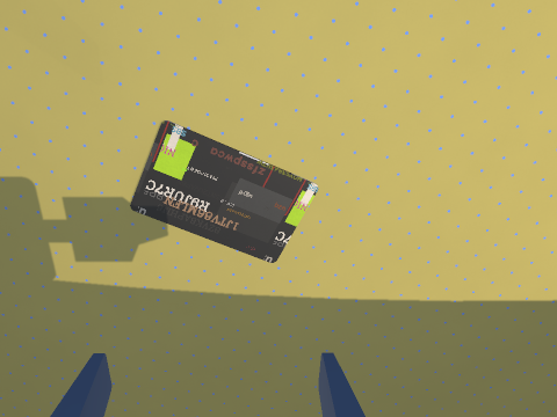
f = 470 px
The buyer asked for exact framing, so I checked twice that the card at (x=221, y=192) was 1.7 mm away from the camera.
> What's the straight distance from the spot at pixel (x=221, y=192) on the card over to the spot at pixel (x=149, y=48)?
Approx. 78 mm
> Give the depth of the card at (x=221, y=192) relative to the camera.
1.7 mm can't be right. It looks like about 241 mm.
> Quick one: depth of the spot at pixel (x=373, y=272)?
Approx. 271 mm
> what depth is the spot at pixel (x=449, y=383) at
Approx. 318 mm
